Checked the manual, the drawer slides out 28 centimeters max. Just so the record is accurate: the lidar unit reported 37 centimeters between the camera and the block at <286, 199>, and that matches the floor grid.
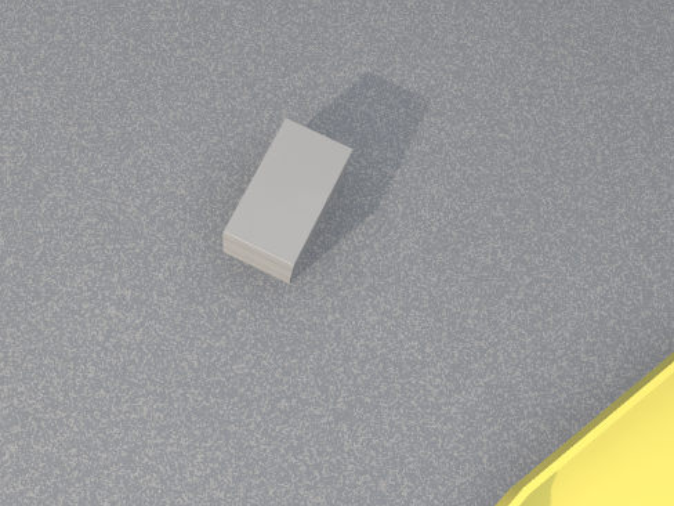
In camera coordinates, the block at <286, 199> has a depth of 37 centimeters.
